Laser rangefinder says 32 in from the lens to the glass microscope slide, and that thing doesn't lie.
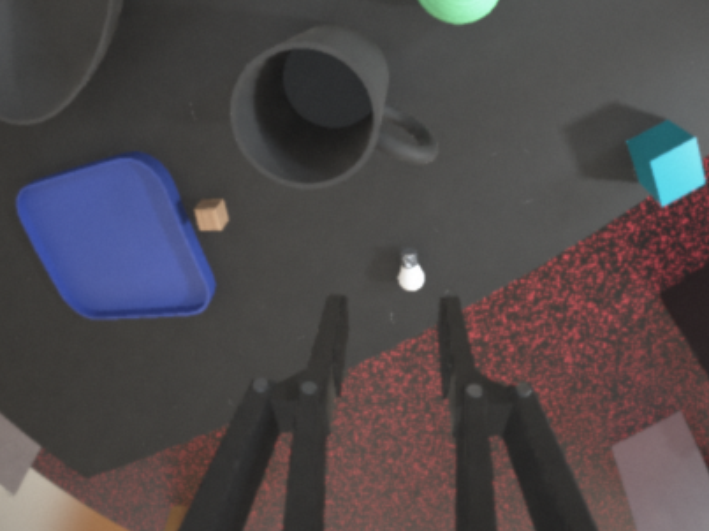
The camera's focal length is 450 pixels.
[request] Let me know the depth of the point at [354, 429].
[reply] 73 in
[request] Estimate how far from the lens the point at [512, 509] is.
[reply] 91 in
